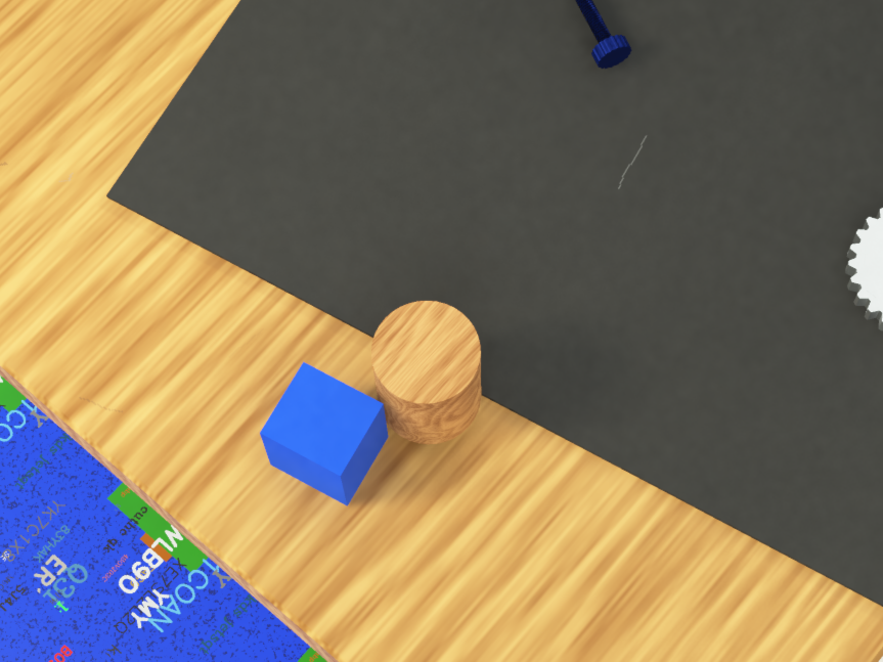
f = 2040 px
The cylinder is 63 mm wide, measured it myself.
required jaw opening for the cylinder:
63 mm.
